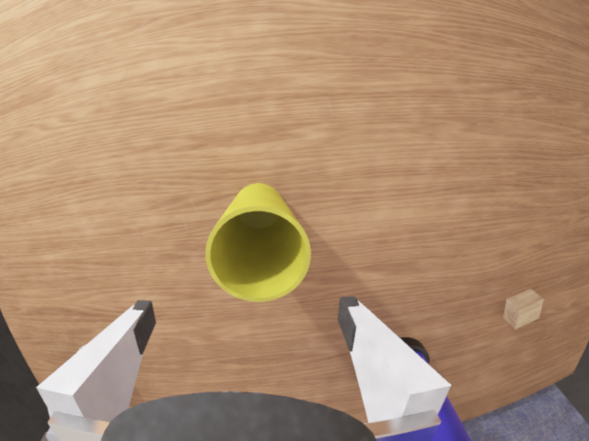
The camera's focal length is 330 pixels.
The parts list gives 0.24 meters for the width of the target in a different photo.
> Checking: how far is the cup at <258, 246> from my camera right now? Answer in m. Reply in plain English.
Close to 0.277 meters.
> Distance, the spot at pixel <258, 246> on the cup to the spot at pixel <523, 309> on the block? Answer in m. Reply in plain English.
0.359 meters
